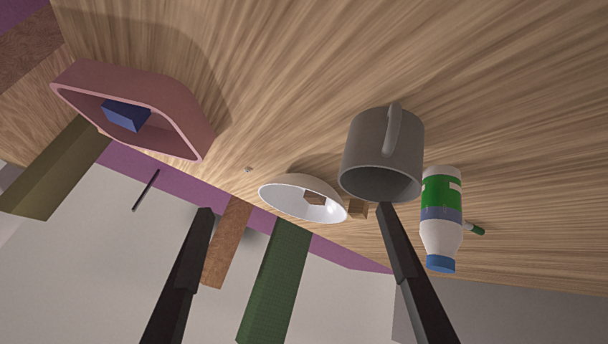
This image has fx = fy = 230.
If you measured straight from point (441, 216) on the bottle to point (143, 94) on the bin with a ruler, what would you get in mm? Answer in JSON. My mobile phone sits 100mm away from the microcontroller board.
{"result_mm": 400}
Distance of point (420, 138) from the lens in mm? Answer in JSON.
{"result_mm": 248}
